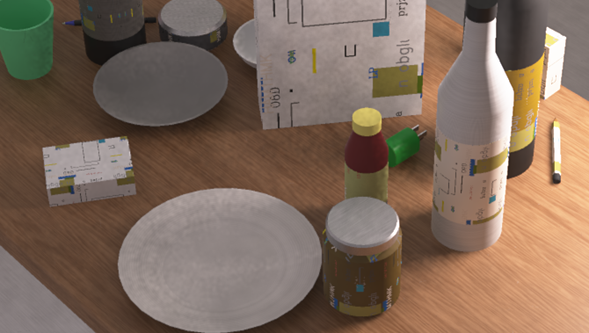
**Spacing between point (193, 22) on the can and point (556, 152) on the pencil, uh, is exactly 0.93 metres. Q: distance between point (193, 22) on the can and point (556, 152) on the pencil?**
0.93 metres

